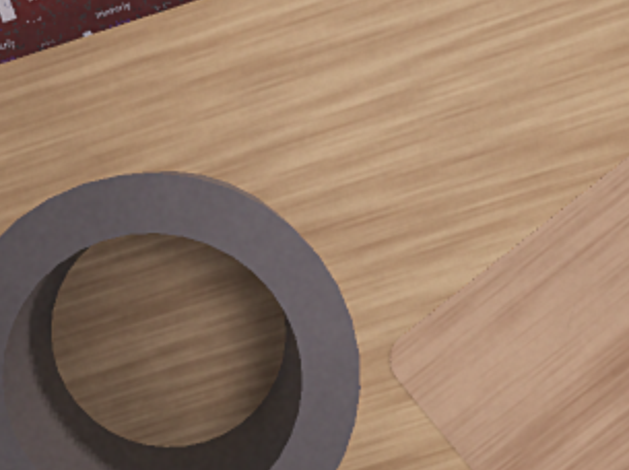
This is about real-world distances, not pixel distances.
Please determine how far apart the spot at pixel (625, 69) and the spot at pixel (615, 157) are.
My estimate is 1.1 in.
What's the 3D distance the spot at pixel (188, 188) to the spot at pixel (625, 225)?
Roughly 5.7 in in a straight line.
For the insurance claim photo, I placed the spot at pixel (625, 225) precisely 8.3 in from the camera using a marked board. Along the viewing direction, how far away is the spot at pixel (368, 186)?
The camera is 7.9 in from the spot at pixel (368, 186).
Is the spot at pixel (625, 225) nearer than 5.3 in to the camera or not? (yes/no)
No
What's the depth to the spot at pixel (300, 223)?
The camera is 7.8 in from the spot at pixel (300, 223).
